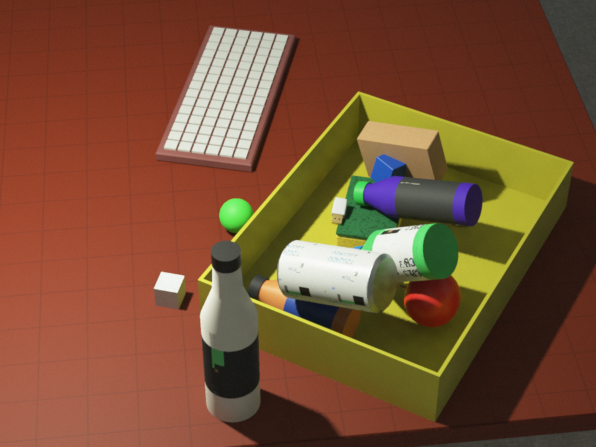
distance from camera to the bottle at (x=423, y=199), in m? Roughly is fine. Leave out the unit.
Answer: 1.6
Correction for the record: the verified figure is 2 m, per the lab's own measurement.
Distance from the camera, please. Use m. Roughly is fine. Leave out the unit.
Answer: 2
